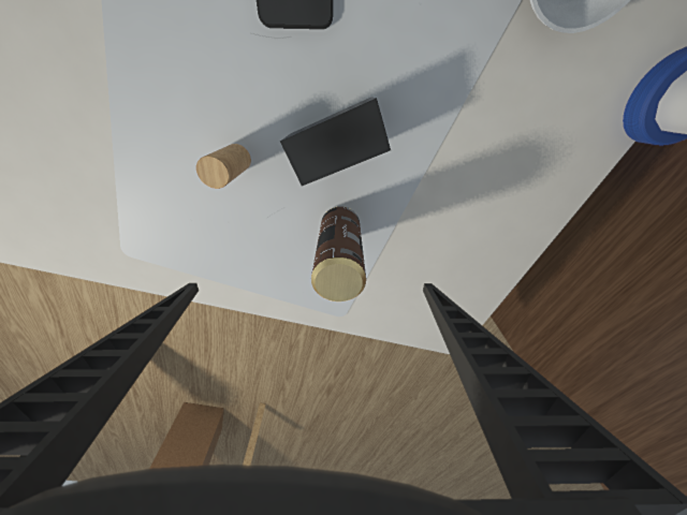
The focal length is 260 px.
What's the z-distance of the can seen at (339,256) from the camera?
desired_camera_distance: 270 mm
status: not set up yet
roughly 234 mm
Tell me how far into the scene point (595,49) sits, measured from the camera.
roughly 256 mm
